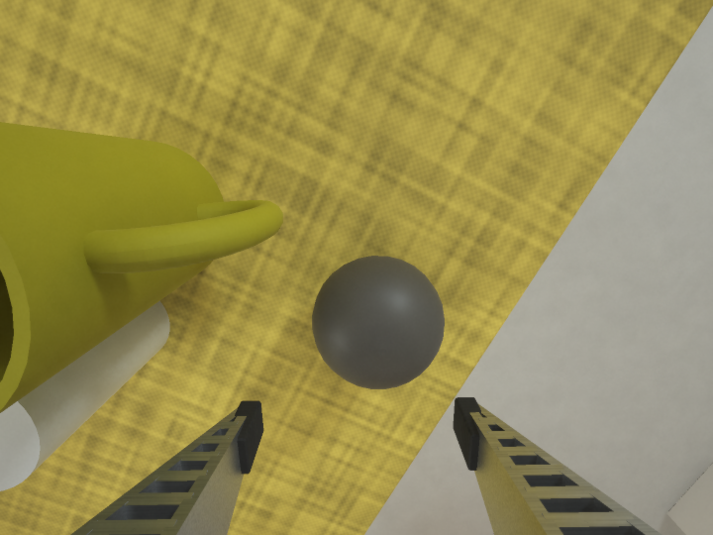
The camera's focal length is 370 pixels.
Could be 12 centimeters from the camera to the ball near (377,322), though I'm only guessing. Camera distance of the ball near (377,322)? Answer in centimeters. 13.2 centimeters
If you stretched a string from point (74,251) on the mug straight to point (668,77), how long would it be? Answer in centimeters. 112.3 centimeters
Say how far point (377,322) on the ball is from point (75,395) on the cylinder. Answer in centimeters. 10.4 centimeters
